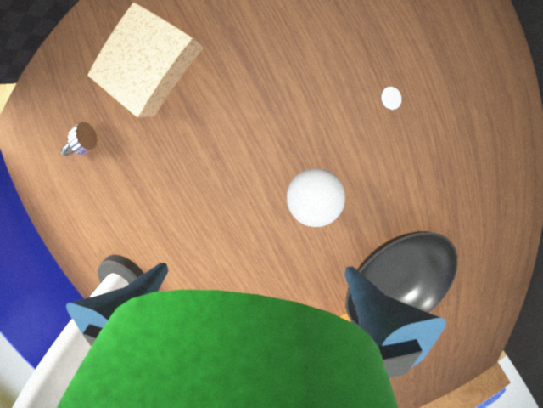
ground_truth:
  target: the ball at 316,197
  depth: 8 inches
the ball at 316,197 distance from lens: 8 inches
